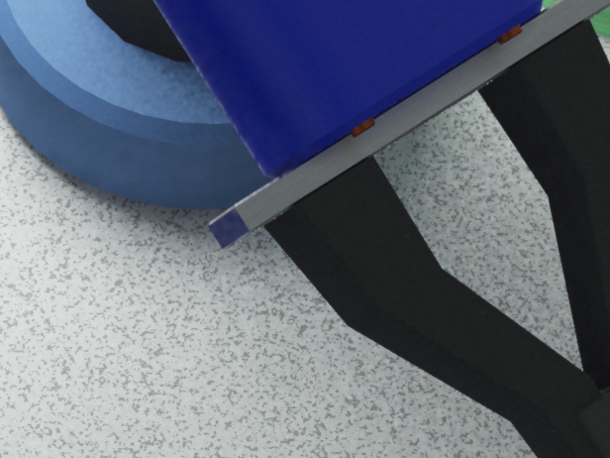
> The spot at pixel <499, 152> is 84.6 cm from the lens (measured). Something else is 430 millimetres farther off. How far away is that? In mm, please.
1276
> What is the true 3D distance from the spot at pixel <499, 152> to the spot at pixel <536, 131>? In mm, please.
244
